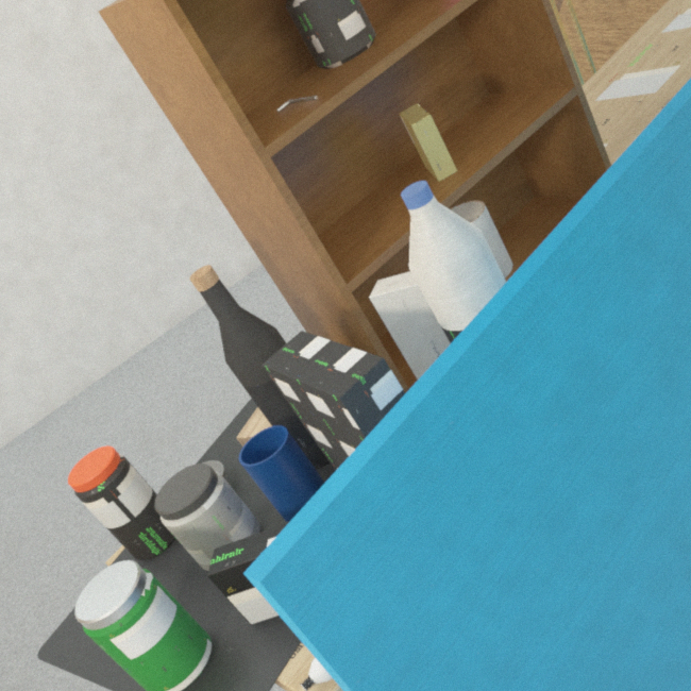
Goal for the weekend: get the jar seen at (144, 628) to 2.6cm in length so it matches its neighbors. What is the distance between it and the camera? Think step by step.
True size ≈ 15.4 cm
Endpoints: (93, 578), (195, 679)
Size in pixels = √((195 - 93)² + (679 - 578)²) = 144 px
Focal length ≈ 880 px
Depth = focal length × true size / size in pixels = 880 × 15.4 / 144 = 94.1 cm
